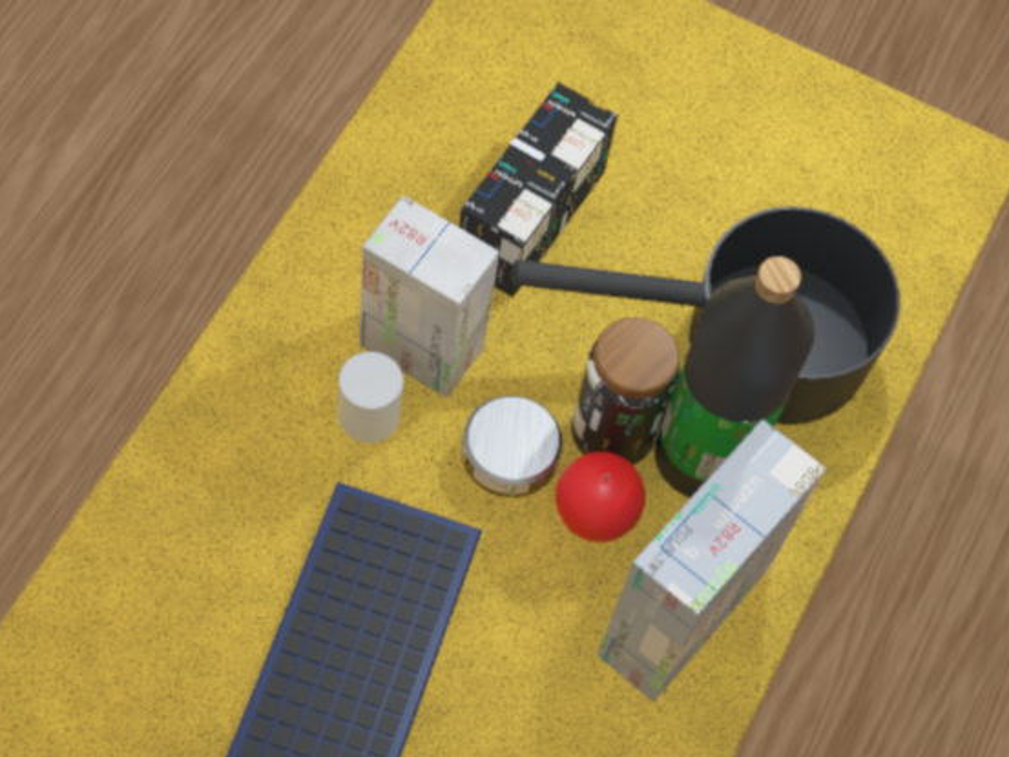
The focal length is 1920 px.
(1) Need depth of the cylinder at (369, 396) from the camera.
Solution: 1.6 metres
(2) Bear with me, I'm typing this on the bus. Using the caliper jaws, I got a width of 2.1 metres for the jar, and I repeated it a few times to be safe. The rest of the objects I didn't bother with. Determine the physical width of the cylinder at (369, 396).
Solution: 0.05 metres
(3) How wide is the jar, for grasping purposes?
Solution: About 0.07 metres, going by the photo. Is 2.1 metres a typo?
